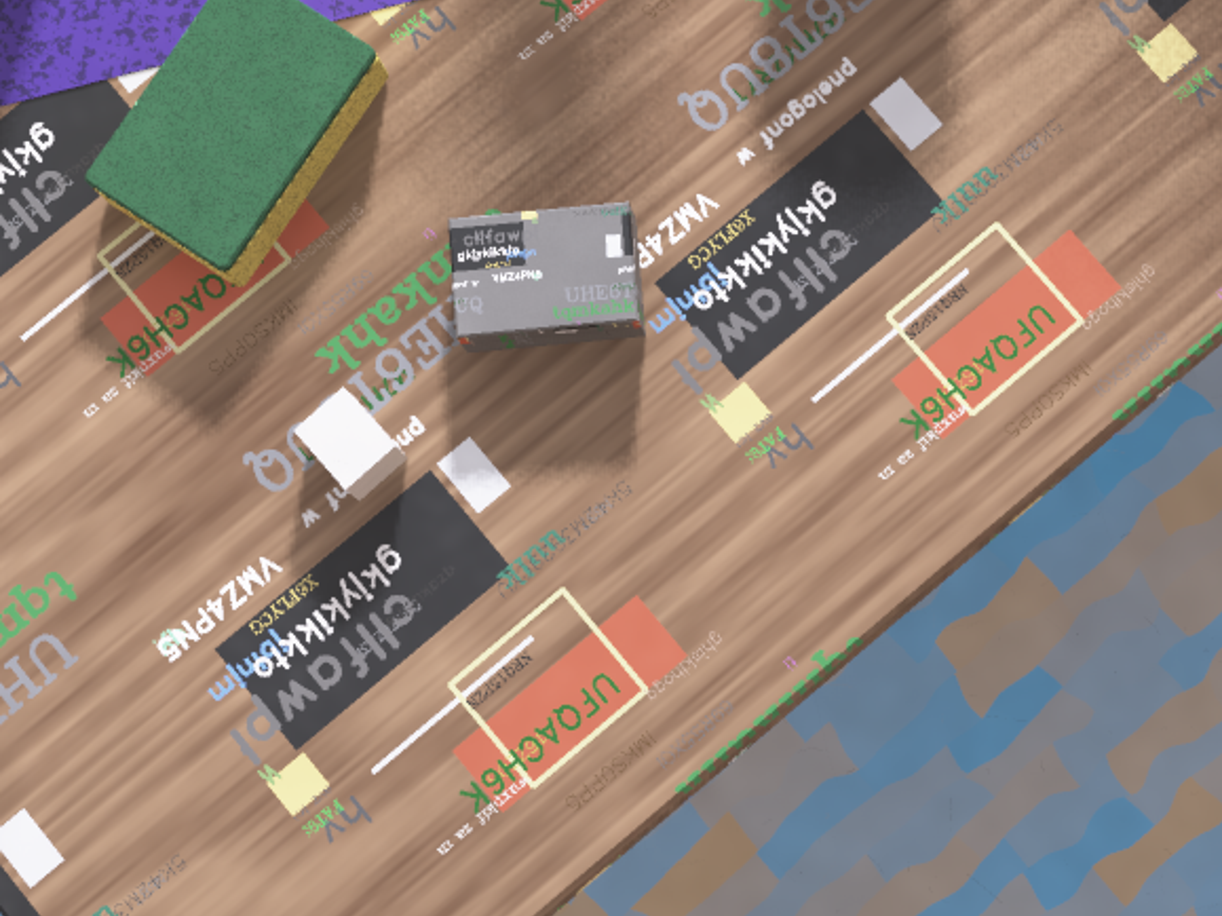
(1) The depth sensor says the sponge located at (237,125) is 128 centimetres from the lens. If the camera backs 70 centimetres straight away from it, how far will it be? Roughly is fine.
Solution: Going by the figure you gave, it's 198 centimetres.
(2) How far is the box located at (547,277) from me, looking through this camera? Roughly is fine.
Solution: That's 127 centimetres.
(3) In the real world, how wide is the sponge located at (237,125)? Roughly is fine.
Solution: 7 centimetres
